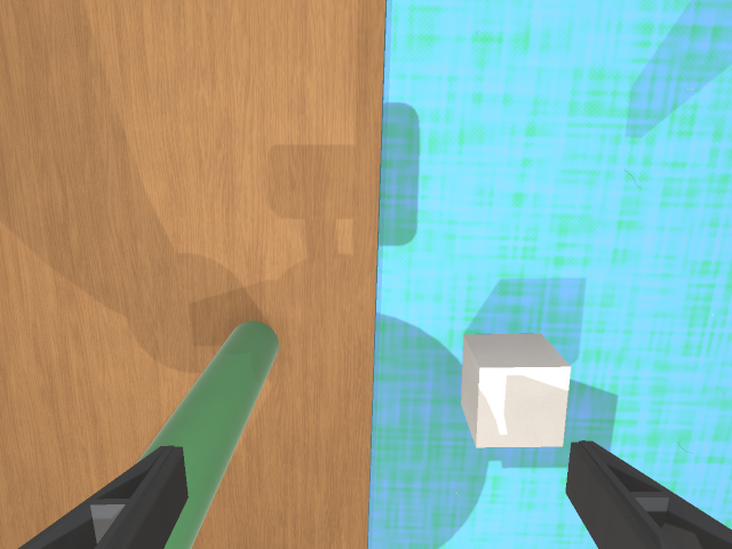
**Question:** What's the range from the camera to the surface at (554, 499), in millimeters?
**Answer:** 236 mm.

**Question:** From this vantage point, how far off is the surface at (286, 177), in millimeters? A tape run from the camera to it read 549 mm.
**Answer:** 549 mm.

